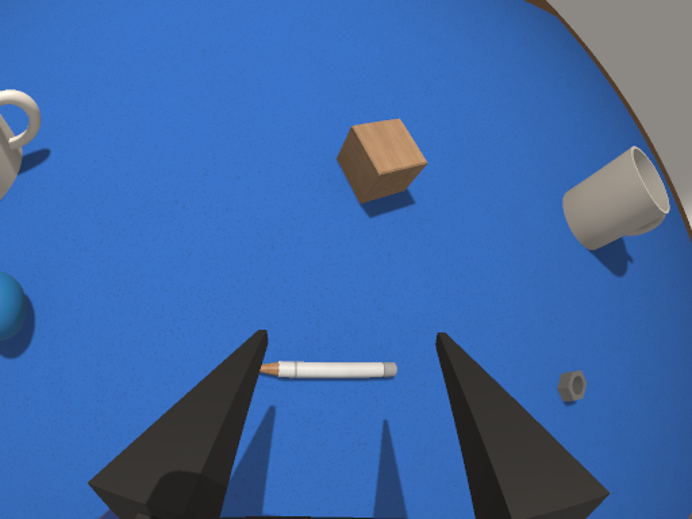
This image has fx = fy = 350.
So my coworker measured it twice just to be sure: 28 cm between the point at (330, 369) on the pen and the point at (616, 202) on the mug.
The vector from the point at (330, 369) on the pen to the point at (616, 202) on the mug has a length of 28 cm.
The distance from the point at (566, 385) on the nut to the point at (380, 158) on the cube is 22.2 cm.
